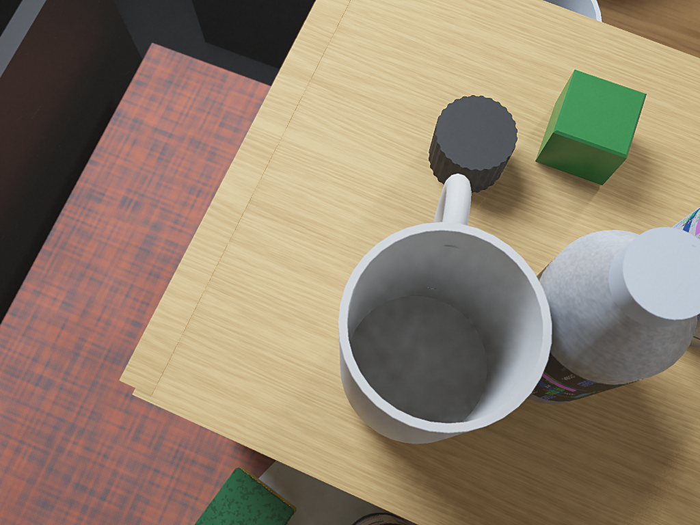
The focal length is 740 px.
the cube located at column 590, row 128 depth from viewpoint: 36 cm.
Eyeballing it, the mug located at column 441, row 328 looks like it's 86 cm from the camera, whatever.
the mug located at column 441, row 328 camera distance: 36.6 cm.
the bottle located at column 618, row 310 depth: 24.5 cm.
